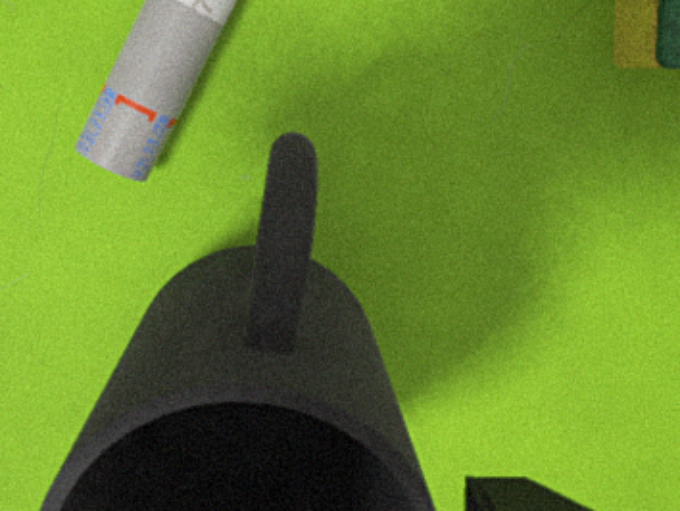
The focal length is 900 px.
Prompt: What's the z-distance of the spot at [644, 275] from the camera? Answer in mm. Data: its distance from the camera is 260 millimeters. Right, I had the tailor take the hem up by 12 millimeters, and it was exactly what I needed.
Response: 260 millimeters

